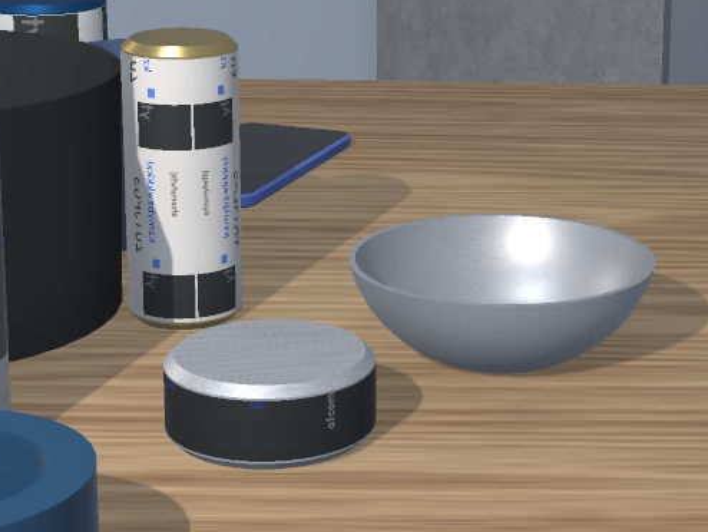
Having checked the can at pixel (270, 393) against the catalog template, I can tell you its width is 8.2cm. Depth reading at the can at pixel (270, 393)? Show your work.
True size = 8.2 cm (given)
Edge pixels: (164, 393), (374, 393)
Size in pixels = 374 - 164 = 210 px
Focal length ≈ 2040 px
Distance = focal length × true size / size in pixels = 2040 × 8.2 / 210 = 79.7 cm
